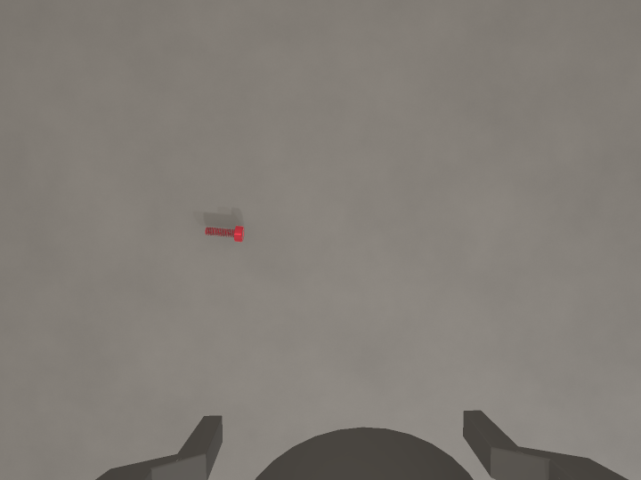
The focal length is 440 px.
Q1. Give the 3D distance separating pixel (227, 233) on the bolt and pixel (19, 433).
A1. 21.6 centimeters

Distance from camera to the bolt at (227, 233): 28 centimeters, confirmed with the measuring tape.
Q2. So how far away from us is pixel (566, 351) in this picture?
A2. 29.8 centimeters

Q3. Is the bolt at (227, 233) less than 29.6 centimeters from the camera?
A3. Yes

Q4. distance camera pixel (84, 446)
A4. 30 centimeters

